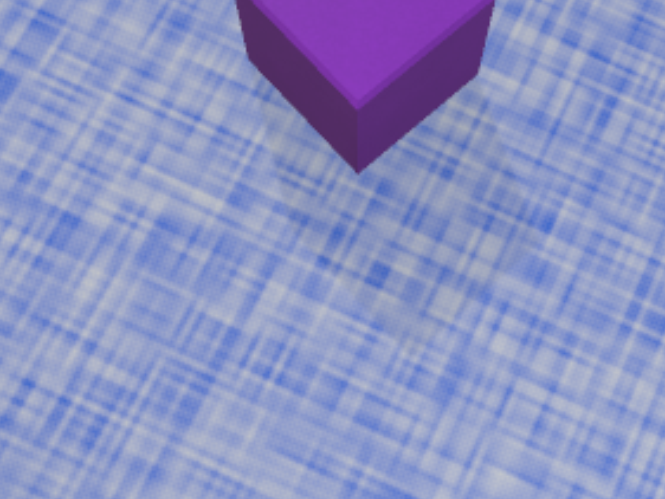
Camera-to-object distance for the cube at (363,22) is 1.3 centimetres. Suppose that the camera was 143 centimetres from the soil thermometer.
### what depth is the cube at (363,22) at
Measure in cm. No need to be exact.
It looks closer to 17 centimetres, so I'd double-check that 1.3 centimetres.

